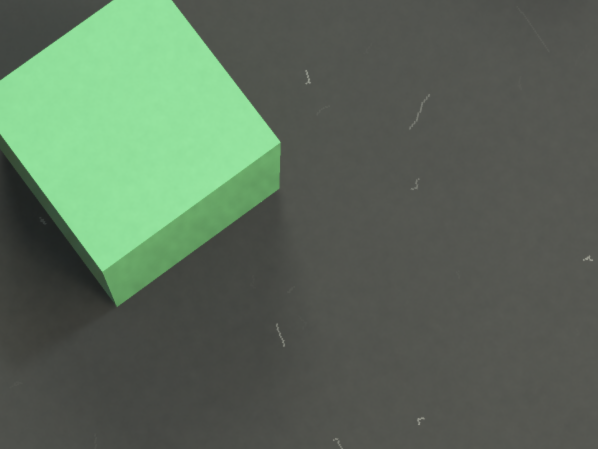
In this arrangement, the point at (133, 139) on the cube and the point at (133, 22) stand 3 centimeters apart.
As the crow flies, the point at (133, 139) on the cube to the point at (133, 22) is 3 centimeters.
